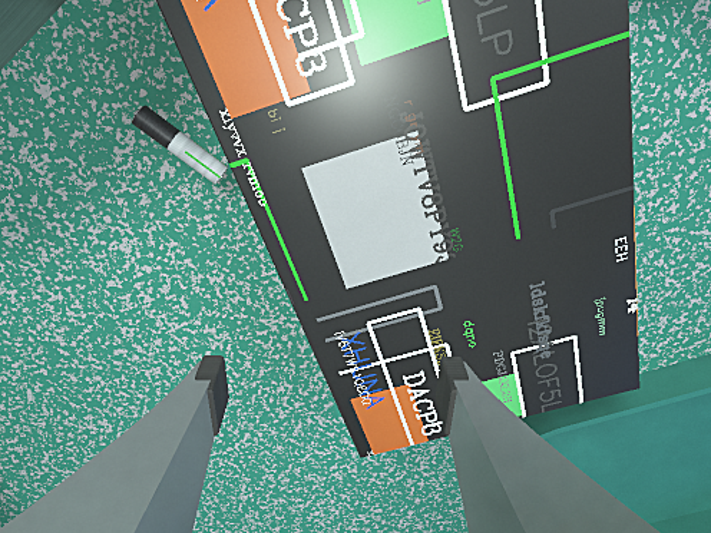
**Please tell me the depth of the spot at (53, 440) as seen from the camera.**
303 millimetres.

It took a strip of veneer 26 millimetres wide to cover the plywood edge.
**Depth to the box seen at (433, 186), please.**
181 millimetres.

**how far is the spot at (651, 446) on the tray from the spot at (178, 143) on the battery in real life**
358 millimetres.

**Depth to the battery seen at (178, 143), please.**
209 millimetres.

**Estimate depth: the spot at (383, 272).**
197 millimetres.

